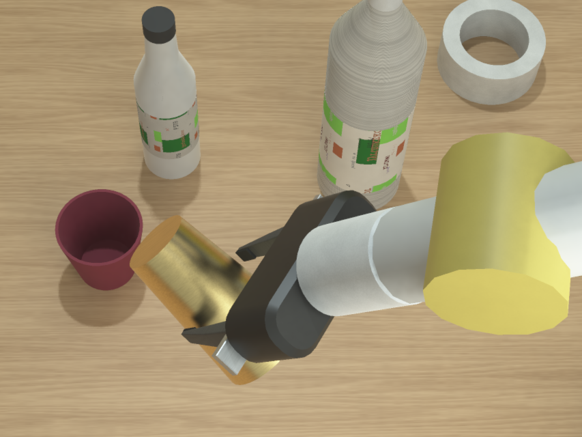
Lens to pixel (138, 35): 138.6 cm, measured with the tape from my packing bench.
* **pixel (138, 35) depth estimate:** 138.6 cm
